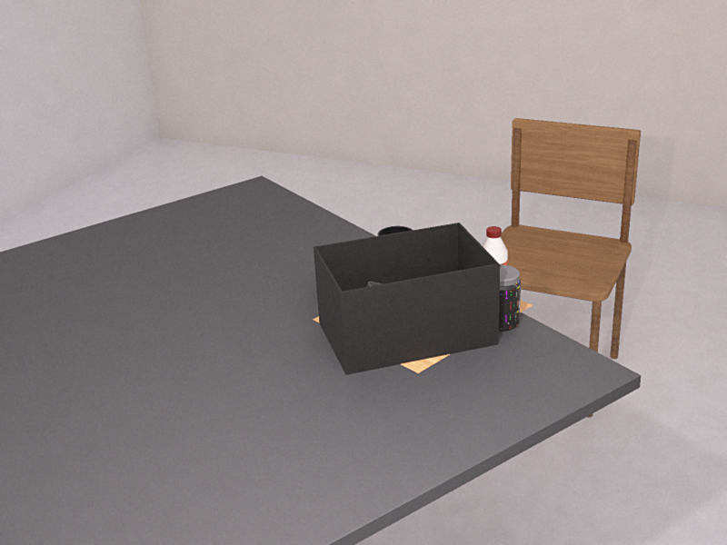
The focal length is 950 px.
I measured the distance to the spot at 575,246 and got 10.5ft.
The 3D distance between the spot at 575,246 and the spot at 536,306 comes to 2ft.
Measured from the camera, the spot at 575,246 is 10.5ft away.
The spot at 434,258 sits 6.3ft from the camera.
